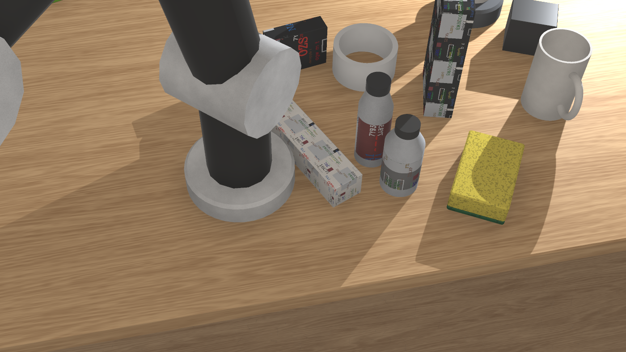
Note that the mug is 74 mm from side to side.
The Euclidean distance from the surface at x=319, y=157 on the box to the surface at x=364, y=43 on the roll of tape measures 250 mm.
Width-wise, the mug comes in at 74 mm.
